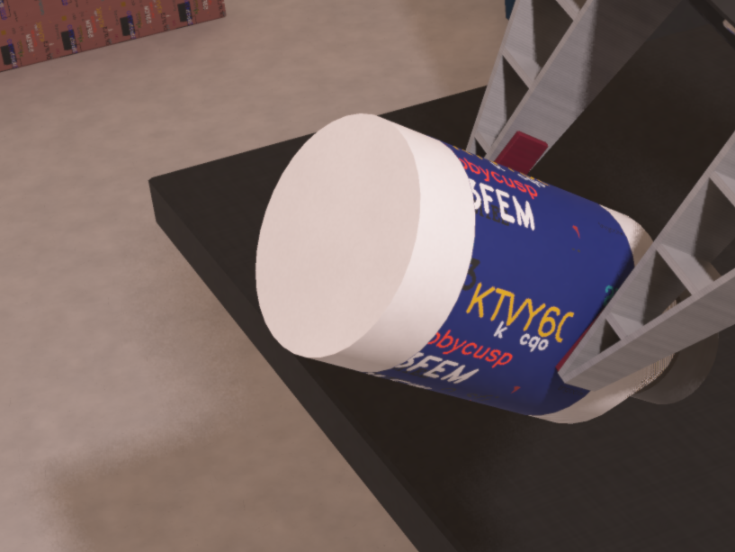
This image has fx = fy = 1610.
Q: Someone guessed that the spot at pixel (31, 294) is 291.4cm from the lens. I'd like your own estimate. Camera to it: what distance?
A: 258.9cm.
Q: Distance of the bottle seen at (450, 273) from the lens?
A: 31.7cm.
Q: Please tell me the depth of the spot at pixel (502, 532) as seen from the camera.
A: 58.5cm.
